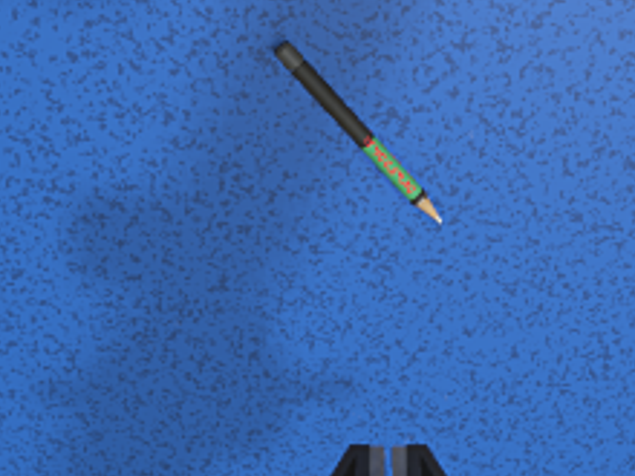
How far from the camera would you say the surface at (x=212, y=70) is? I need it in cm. 31.9 cm
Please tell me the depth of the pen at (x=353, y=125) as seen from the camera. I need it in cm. 32.1 cm
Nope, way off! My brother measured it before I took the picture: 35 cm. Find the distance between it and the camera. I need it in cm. 35 cm
